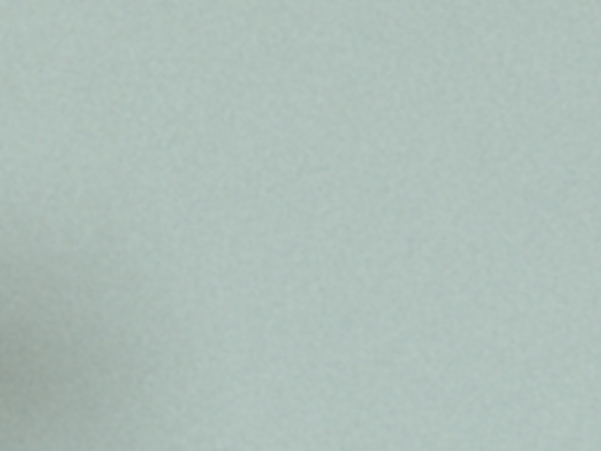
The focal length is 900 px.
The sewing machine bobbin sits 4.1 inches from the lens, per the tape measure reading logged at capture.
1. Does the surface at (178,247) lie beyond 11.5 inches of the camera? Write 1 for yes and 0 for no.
0
